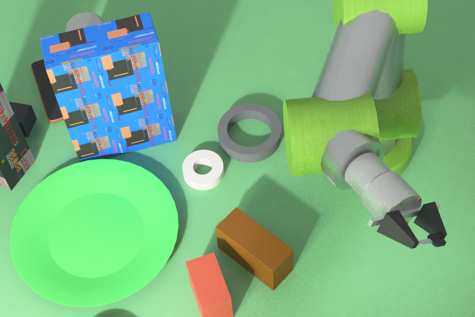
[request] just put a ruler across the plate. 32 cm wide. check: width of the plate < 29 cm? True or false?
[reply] false
